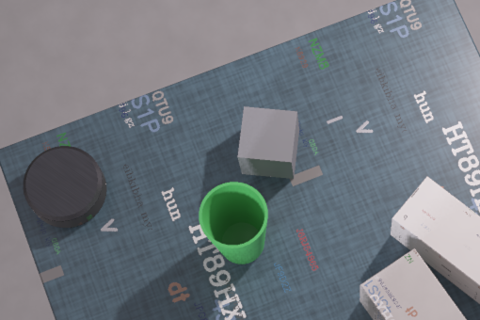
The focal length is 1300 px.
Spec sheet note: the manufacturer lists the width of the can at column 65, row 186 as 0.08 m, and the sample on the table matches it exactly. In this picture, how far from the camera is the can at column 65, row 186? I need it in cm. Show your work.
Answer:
True span ≈ 8.0 cm (from the question)
Edge pixels: (32, 208), (98, 164)
Apparent span = √((98 - 32)² + (208 - 164)²) = 79 px
Distance = focal length · true span / apparent span = 1300 · 8.0 / 79 = 131.6 cm
